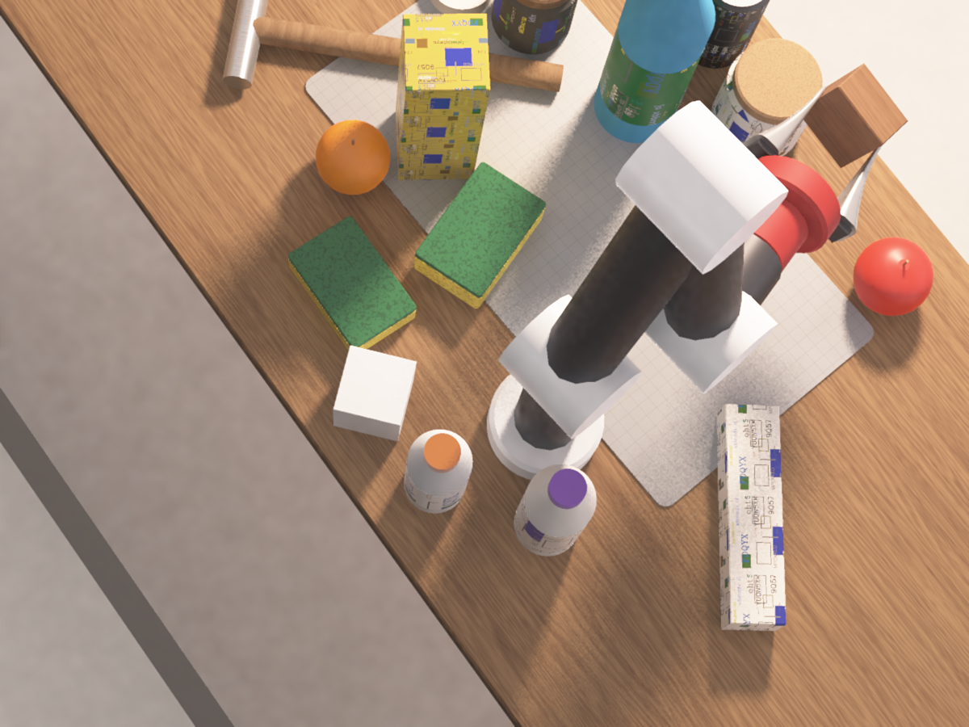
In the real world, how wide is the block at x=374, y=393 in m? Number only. 0.06
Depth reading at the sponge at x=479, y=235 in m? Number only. 1.59
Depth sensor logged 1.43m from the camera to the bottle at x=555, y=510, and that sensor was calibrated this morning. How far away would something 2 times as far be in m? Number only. 2.86
